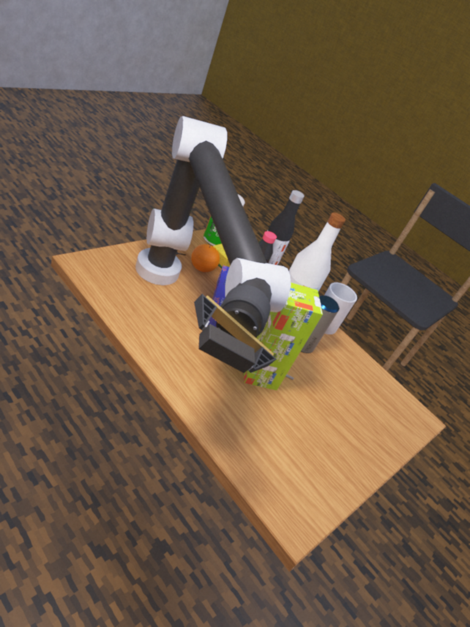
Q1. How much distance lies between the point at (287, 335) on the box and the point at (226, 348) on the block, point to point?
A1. It comes to 0.292 metres.

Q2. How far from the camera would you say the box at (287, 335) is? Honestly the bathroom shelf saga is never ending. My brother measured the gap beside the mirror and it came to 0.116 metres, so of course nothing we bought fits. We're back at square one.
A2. 0.914 metres or so.

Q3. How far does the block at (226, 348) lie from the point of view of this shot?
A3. Roughly 0.642 metres from the viewpoint.

